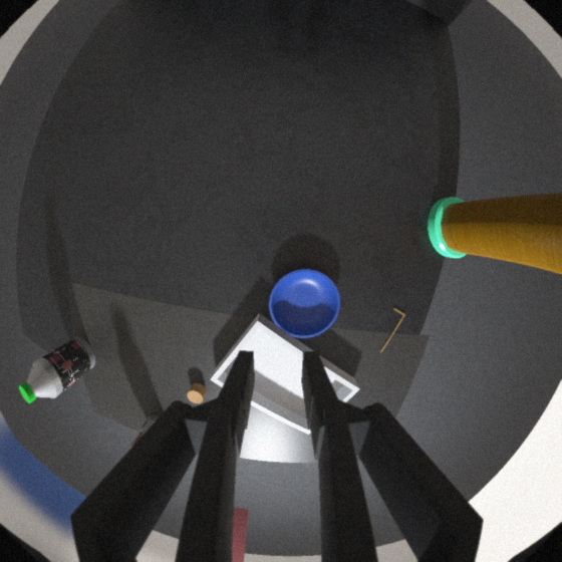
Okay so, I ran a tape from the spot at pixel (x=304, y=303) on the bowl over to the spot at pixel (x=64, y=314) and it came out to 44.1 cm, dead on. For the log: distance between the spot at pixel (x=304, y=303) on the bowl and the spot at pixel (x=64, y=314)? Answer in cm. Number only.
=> 44.1
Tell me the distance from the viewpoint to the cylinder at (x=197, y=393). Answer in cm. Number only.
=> 29.9
